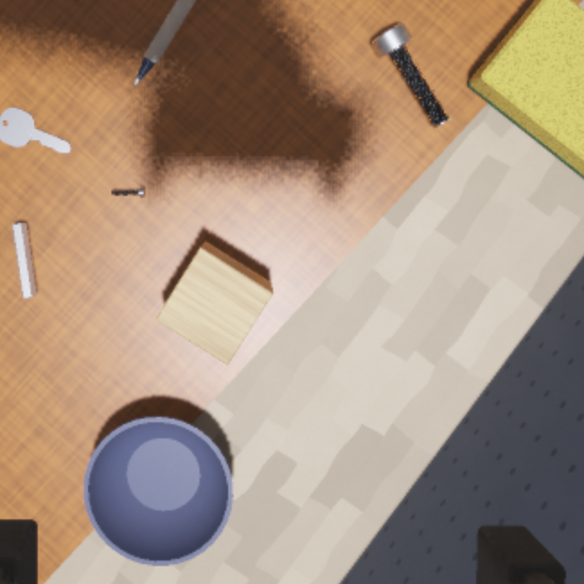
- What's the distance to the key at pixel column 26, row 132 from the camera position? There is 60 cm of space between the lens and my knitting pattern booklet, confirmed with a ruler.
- about 46.4 cm
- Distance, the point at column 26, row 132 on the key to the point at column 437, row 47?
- about 26.4 cm
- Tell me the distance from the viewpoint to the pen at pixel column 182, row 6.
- about 45.3 cm
